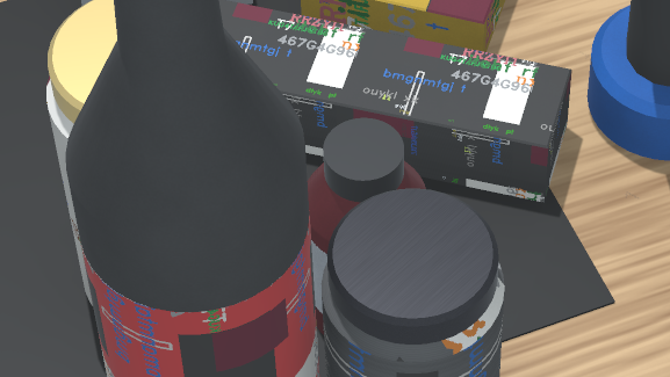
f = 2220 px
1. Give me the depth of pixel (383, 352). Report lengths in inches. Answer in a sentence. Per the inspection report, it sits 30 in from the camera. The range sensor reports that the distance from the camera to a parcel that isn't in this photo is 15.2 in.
Pixel (383, 352) sits 30 in from the camera.
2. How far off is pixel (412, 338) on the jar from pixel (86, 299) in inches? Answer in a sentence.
Pixel (412, 338) on the jar and pixel (86, 299) are 7.4 in apart.
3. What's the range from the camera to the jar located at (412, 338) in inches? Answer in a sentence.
The range from the camera to the jar located at (412, 338) is 29.7 in.
